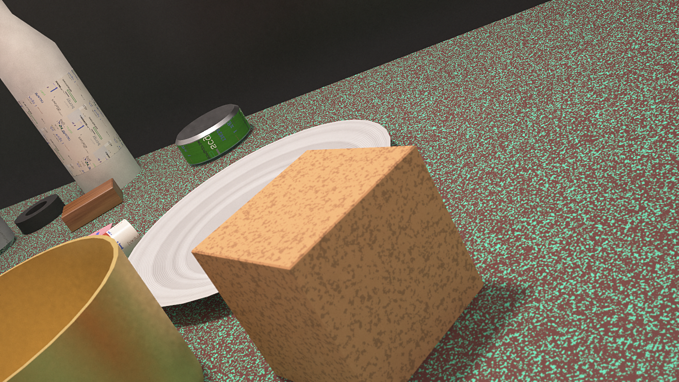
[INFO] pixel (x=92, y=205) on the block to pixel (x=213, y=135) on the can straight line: 17 cm
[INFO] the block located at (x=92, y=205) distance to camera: 83 cm
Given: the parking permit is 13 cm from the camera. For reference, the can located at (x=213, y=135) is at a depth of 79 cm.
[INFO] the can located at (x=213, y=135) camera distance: 79 cm
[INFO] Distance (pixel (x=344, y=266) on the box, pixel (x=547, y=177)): 18 cm
